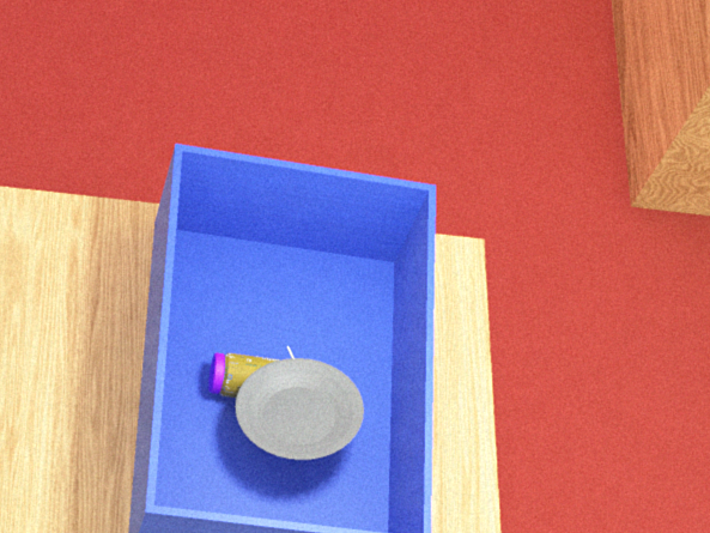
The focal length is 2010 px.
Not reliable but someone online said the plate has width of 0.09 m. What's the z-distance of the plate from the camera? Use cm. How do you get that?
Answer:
Actual size ≈ 18.8 cm
Opposite edges: (236, 409), (363, 409)
Size in pixels = 363 - 236 = 127 px
Distance = focal length × actual size / size in pixels = 2010 × 18.8 / 127 = 297.5 cm
